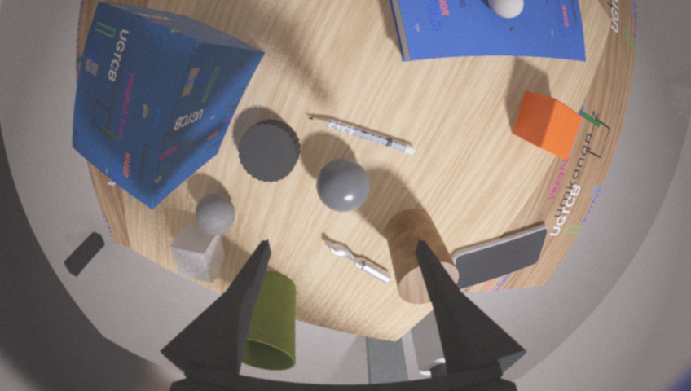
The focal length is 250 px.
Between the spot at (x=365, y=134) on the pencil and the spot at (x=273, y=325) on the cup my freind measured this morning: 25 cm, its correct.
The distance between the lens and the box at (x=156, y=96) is 11 cm.
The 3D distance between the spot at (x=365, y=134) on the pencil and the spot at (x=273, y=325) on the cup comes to 25 cm.
